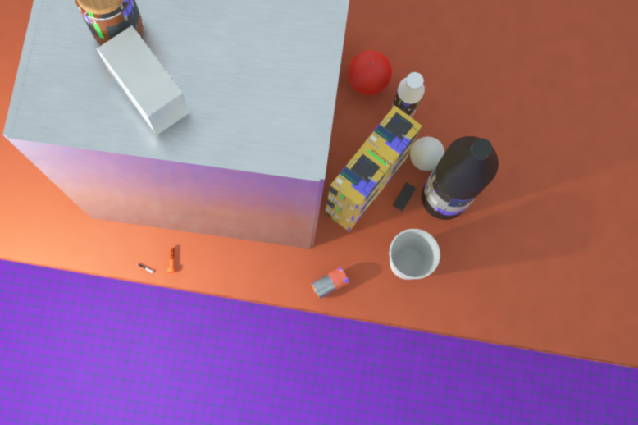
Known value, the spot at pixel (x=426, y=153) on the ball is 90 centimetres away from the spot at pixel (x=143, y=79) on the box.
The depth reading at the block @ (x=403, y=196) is 213.3 centimetres.
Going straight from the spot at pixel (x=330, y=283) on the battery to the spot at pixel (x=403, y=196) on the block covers 29.8 centimetres.
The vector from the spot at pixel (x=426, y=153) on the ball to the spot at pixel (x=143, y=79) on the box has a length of 90 centimetres.
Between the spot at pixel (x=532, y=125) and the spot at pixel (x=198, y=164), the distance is 108.1 centimetres.
